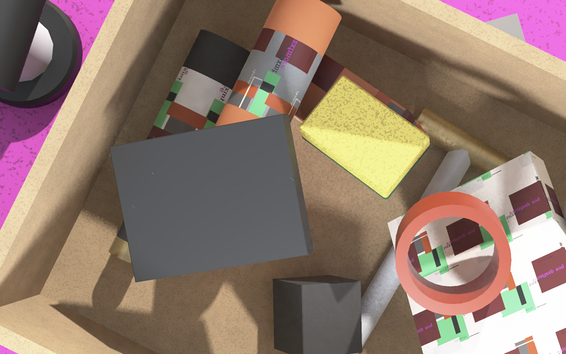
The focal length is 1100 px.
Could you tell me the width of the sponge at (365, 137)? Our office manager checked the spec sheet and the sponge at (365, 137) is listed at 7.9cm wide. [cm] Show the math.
Real size = 7.9 cm (your figure)
No estimate is needed, so the answer is 7.9 cm.
